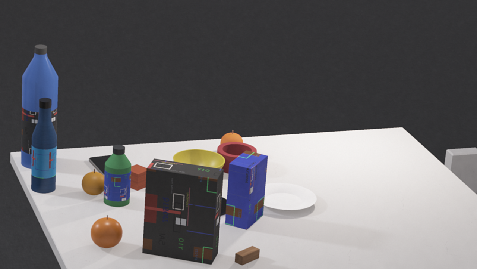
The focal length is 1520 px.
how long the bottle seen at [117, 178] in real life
around 0.15 m
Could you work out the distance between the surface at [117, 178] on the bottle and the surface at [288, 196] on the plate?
around 0.44 m
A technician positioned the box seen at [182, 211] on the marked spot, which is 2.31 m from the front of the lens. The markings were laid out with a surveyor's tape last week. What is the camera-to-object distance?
2.31 m
